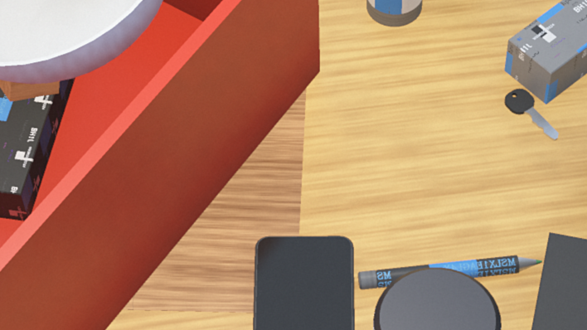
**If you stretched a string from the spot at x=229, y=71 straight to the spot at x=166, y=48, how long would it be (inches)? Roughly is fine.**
About 7 in.

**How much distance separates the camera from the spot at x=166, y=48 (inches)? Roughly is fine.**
About 50 in.

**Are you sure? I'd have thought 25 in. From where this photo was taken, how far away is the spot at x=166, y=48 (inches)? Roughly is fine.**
About 50 in.

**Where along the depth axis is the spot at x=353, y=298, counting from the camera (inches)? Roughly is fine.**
About 45 in.

